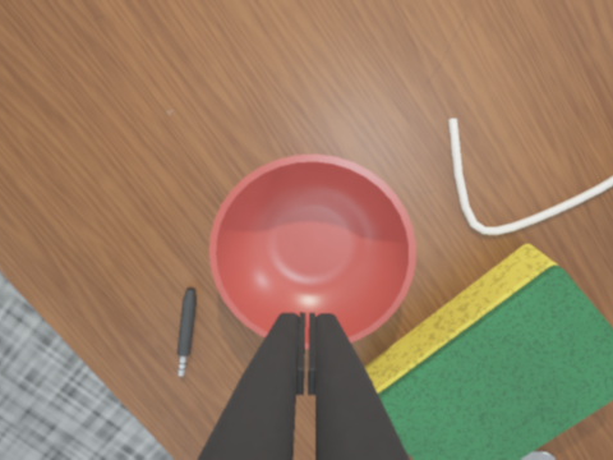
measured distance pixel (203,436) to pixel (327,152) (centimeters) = 18
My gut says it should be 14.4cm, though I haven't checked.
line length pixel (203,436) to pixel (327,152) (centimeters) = 18
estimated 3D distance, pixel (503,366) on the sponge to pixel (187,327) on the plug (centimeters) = 15.6
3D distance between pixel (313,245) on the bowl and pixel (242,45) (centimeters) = 9.9
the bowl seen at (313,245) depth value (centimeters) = 22.8
